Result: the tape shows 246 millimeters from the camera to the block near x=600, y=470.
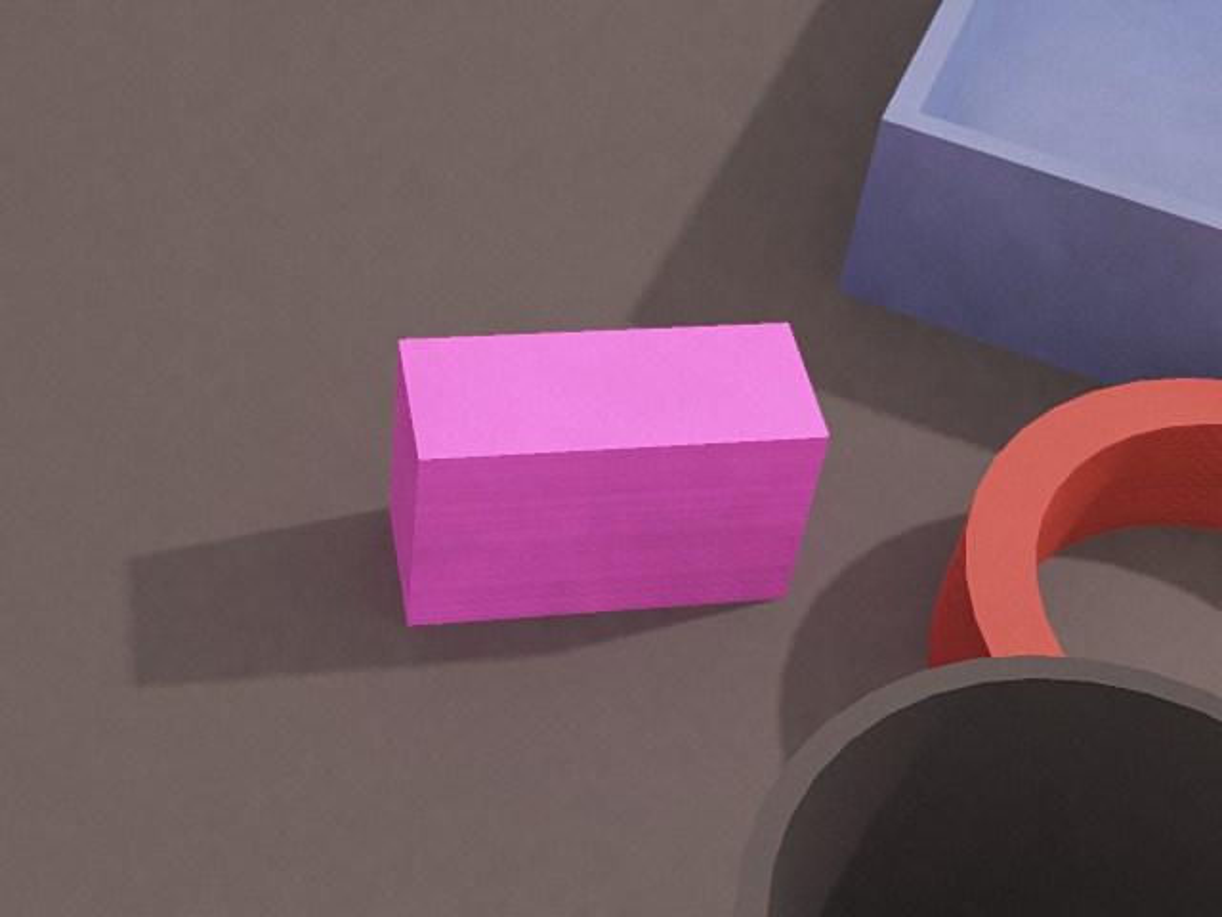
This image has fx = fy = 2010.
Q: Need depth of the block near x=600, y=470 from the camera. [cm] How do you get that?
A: Depth ≈ 24.6 cm (your figure)
Answer: 24.6 cm
